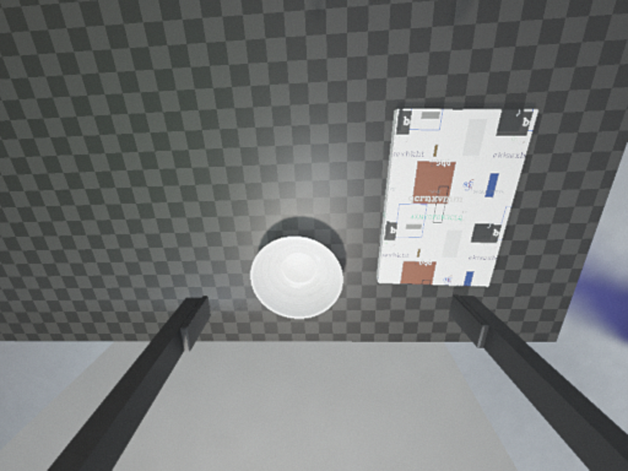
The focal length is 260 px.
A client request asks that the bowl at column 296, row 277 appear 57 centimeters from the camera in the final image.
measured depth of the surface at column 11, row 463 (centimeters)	62.7
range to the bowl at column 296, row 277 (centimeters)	42.7
